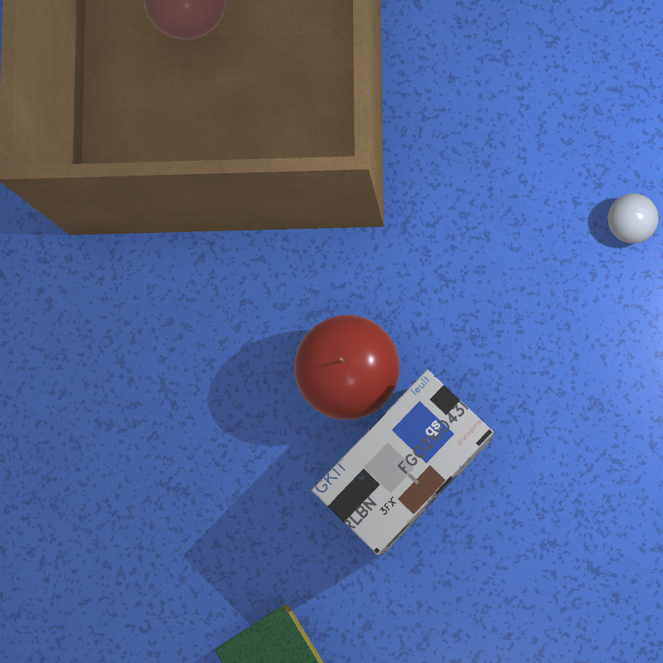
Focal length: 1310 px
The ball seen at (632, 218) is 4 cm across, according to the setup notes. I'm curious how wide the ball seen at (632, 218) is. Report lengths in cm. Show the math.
True span ≈ 4.0 cm (given)
So the width is 4.0 cm.
